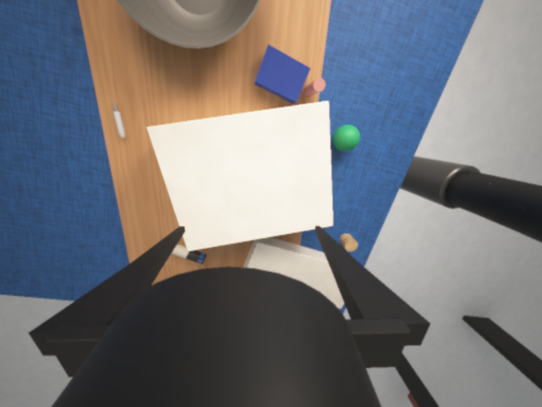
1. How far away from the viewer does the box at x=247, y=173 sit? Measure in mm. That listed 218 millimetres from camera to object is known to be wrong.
293 millimetres
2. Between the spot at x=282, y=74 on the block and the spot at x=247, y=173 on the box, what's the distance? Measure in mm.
158 millimetres
